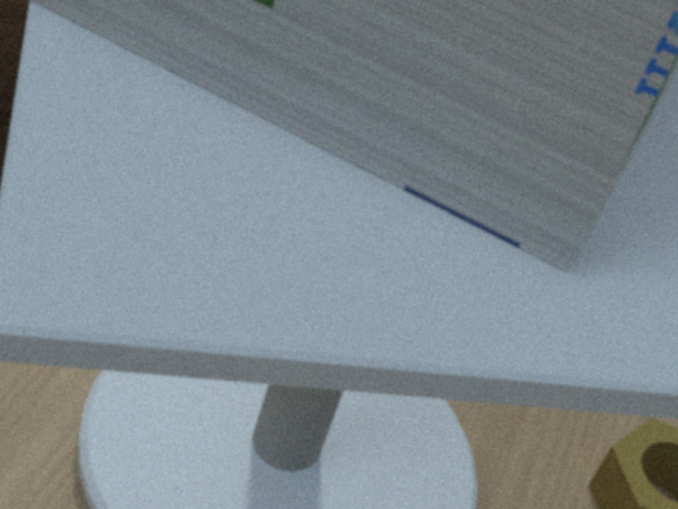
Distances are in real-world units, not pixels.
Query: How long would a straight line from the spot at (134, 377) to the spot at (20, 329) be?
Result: That's roughly 0.19 m.
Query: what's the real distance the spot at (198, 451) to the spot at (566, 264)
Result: Roughly 0.165 m.
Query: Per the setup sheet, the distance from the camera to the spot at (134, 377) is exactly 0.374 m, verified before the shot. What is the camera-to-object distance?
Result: Depth: 0.374 m.
